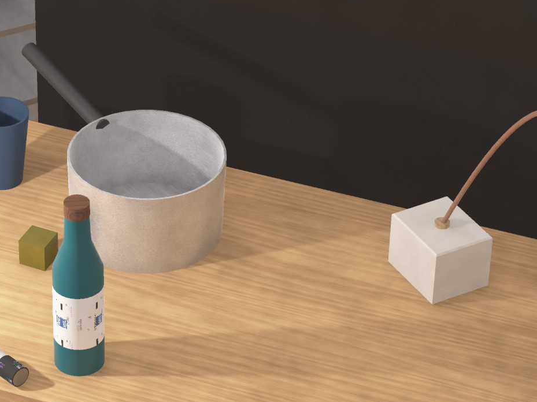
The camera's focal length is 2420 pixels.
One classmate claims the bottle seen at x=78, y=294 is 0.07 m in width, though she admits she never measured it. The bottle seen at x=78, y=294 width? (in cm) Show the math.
Distance from the camera ~ 278.9 cm
Edge pixels: (52, 285), (103, 285)
Size in pixels = 103 - 52 = 51 px
Physical size = distance from the camera * size in pixels / focal length = 278.9 * 51 / 2420 = 5.9 cm
